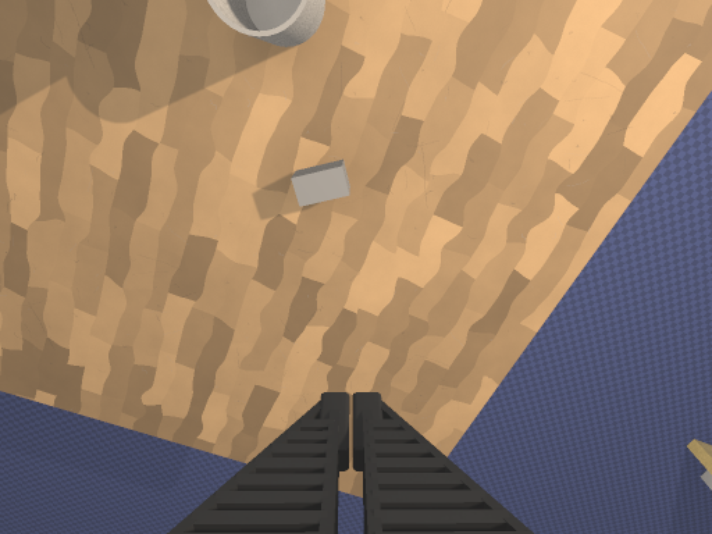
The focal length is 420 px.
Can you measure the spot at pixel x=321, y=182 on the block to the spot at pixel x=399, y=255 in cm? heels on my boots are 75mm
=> 11.5cm
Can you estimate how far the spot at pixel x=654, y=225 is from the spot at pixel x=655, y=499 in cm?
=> 123.2cm
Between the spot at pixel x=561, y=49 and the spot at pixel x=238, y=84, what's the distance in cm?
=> 27.4cm
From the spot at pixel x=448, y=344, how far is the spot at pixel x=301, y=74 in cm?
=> 31.6cm
